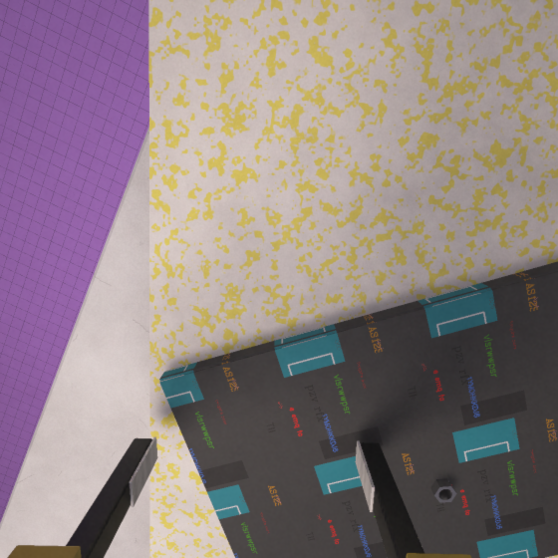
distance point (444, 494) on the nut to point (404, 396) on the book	0.061 metres
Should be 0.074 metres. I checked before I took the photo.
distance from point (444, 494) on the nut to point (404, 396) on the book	0.074 metres
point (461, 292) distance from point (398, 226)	0.052 metres
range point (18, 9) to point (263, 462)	1.368 metres
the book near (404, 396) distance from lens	0.206 metres
